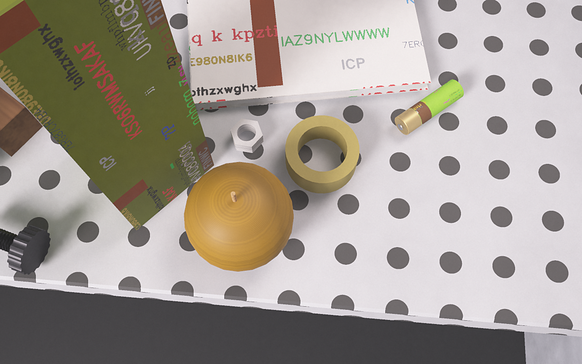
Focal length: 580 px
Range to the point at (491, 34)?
Roughly 423 millimeters.
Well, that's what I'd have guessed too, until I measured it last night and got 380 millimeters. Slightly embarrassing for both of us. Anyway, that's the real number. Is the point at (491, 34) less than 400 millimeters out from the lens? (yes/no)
Yes.
